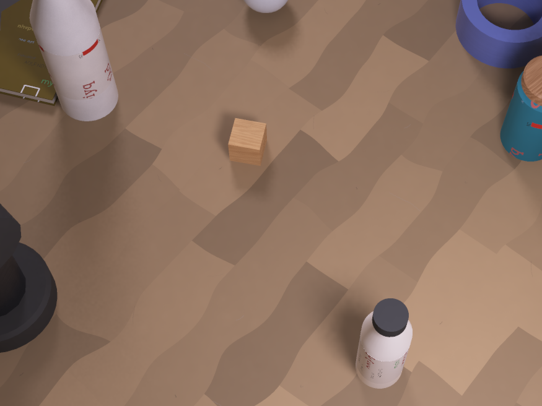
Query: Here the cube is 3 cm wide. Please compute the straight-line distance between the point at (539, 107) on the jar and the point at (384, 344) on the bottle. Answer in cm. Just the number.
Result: 24.6
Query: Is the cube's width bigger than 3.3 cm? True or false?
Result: false
